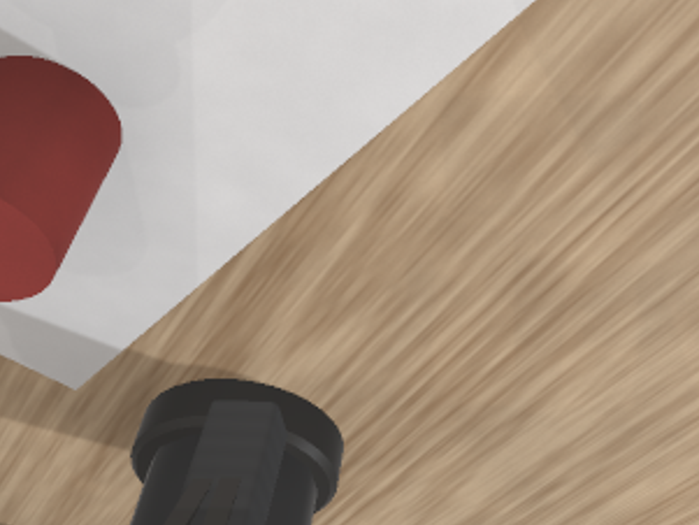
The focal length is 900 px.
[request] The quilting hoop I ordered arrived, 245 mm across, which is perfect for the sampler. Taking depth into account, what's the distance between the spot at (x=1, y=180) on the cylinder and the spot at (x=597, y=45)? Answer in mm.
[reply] Close to 166 mm.
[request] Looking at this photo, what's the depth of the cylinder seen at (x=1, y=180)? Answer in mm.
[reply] Around 252 mm.
